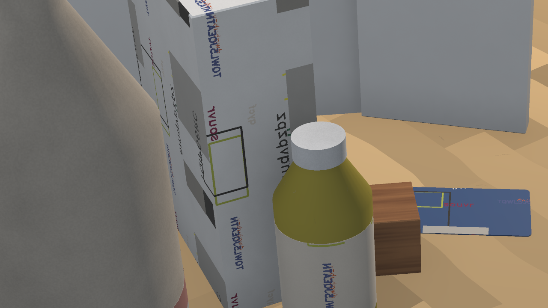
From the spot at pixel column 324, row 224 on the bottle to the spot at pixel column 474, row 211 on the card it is 0.187 m.
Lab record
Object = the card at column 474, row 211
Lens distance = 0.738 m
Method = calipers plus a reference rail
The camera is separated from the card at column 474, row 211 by 0.738 m.
